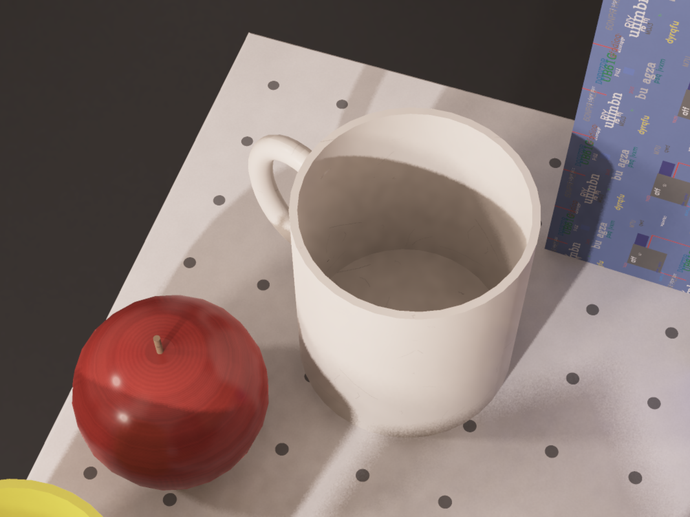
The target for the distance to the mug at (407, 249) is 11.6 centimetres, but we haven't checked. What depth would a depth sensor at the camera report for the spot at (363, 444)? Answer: around 54.2 centimetres
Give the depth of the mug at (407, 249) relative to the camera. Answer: around 58.4 centimetres
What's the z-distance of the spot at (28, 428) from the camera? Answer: around 120.9 centimetres
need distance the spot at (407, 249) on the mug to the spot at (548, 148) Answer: around 8.7 centimetres
